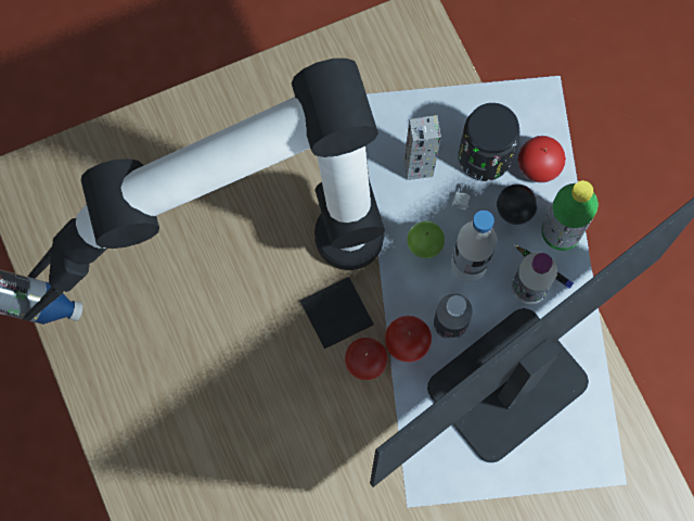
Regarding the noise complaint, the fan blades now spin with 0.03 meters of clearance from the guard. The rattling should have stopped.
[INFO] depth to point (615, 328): 2.89 meters.
